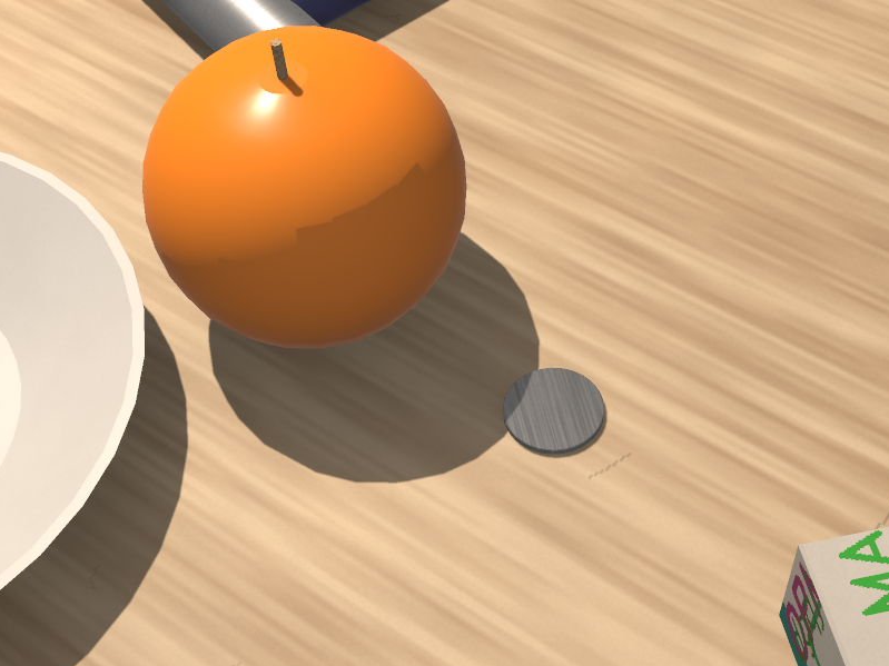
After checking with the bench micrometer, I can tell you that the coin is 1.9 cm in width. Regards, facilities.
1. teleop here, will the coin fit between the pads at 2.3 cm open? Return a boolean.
True
